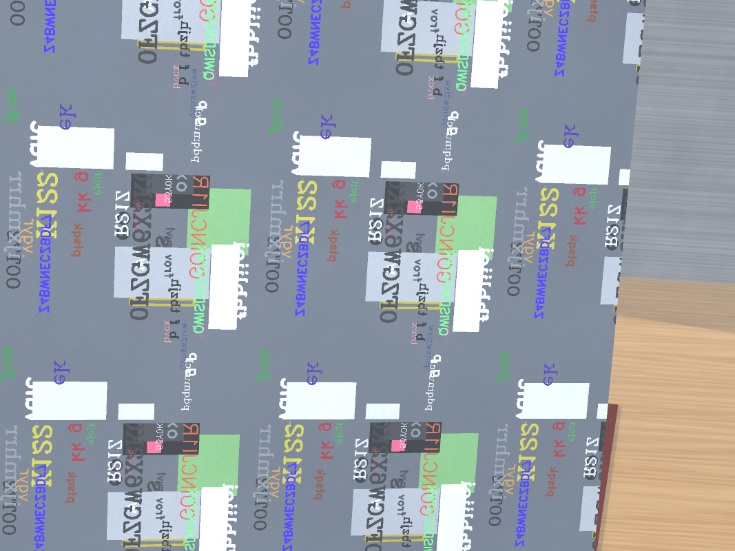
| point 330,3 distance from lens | 37 centimeters. |
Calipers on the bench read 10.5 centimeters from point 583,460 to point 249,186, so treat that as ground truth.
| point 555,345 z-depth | 37.9 centimeters. |
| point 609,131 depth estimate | 37.1 centimeters. |
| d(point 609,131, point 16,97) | 13.3 centimeters. |
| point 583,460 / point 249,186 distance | 10.5 centimeters. |
